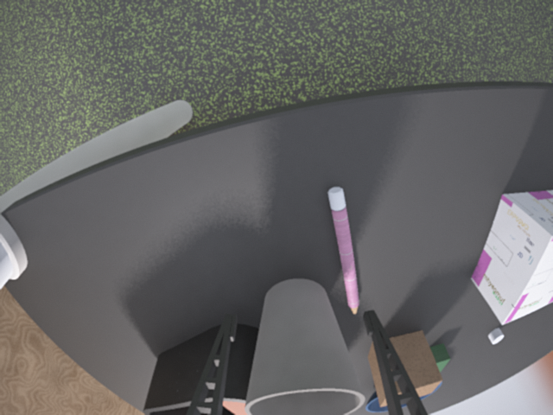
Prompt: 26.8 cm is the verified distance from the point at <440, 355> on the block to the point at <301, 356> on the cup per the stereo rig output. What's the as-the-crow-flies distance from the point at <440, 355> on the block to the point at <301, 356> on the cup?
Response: 26.8 cm

